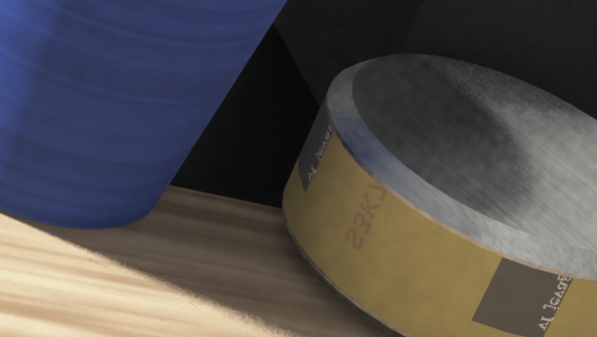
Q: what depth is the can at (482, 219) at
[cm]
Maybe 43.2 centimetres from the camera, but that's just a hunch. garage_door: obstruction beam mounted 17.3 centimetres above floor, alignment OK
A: ~51.9 centimetres.
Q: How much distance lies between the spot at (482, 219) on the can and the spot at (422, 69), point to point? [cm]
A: ~6.3 centimetres.
